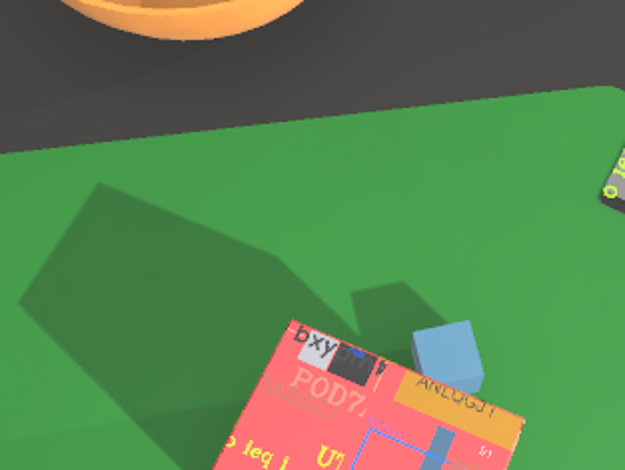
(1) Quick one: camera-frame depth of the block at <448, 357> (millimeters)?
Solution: 334 millimeters.
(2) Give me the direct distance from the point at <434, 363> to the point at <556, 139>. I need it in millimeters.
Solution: Looks like 125 millimeters.
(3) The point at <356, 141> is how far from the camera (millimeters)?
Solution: 403 millimeters.
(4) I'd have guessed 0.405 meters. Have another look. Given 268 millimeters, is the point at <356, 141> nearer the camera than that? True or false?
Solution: false
